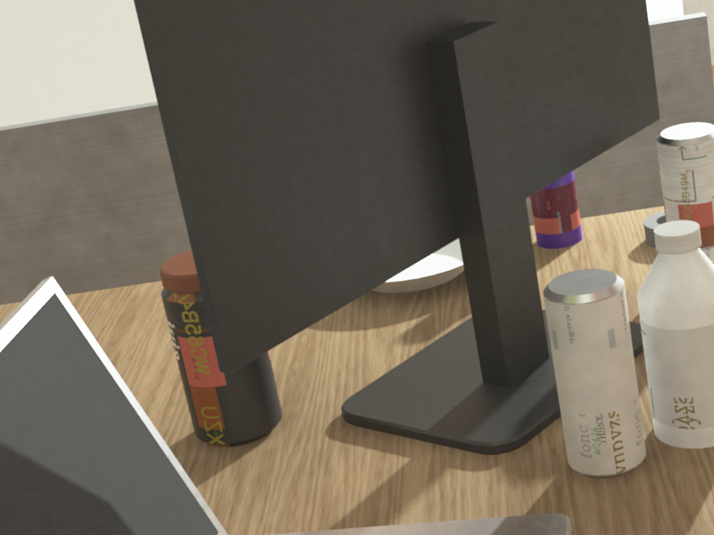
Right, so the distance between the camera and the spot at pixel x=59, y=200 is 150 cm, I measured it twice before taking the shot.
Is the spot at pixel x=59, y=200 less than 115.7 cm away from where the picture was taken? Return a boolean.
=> false
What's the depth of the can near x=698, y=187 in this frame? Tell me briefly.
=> 102.1 cm from the camera.
